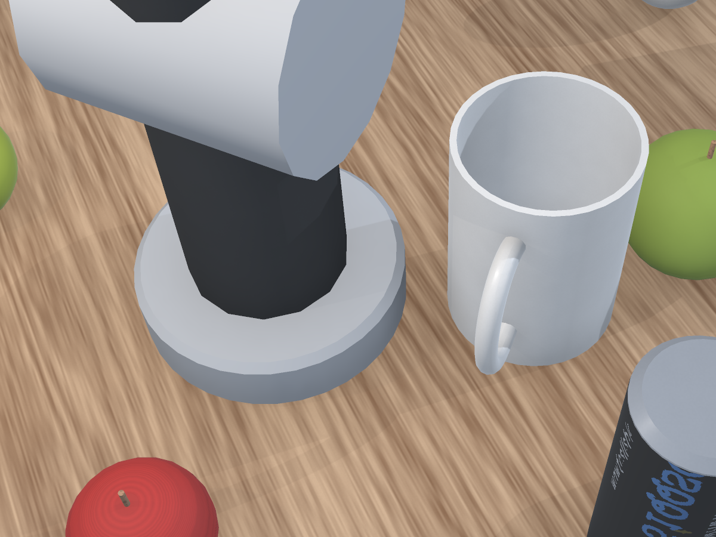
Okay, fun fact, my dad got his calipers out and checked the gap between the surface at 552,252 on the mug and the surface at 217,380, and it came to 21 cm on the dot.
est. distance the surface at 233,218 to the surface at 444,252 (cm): 19
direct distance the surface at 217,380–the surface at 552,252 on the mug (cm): 21
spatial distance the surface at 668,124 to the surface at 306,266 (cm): 31
